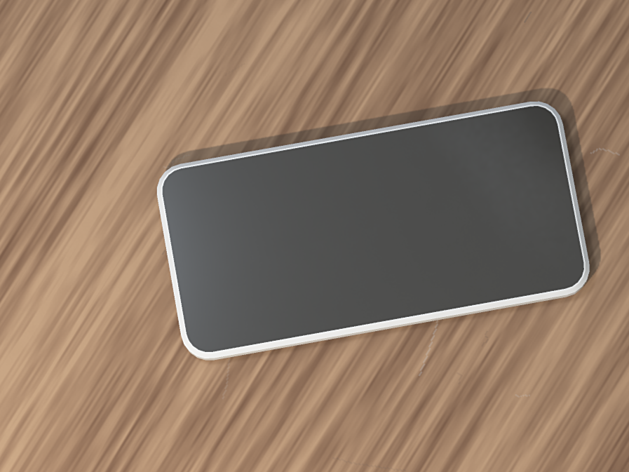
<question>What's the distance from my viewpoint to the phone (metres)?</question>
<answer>1.24</answer>
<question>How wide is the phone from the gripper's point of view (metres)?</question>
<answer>0.07</answer>
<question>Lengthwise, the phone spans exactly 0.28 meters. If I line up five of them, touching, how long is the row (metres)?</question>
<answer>1.4</answer>
